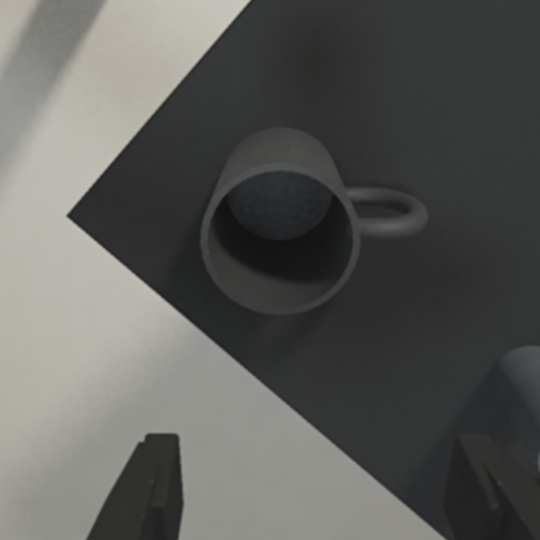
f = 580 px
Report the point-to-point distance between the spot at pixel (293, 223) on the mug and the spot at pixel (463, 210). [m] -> 0.098
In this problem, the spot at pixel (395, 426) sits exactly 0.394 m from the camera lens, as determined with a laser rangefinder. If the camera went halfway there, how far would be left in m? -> 0.197
